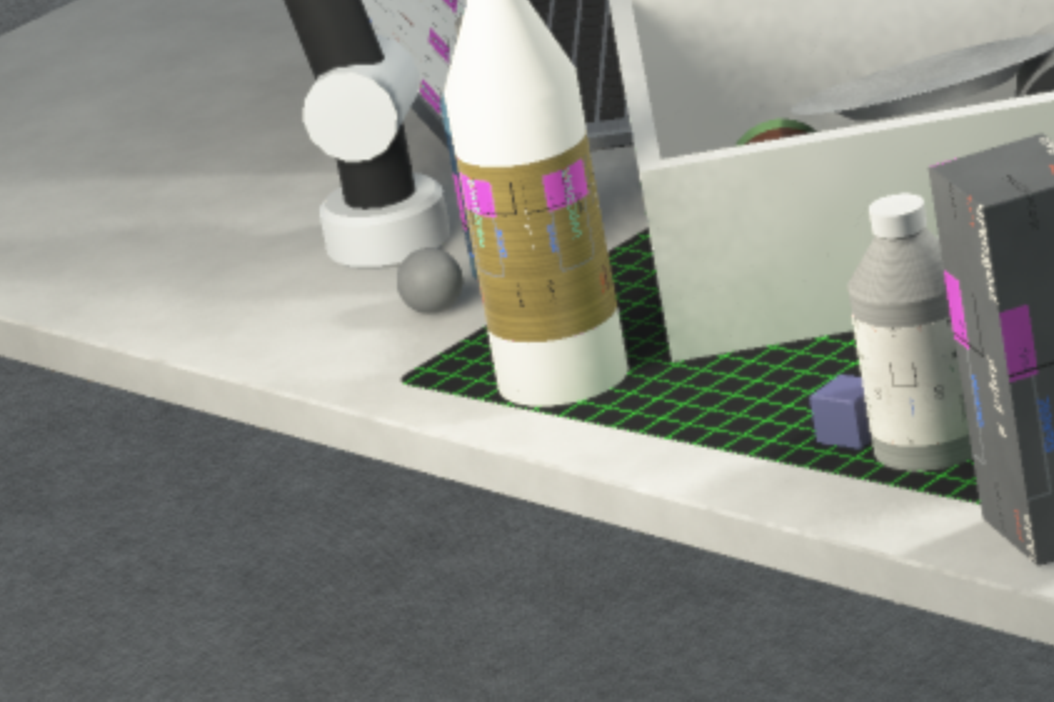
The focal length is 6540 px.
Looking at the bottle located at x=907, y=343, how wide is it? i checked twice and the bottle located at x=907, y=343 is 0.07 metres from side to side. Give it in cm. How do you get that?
Actual span ≈ 7.0 cm (given)
There's nothing to calculate: the width is 7.0 cm.
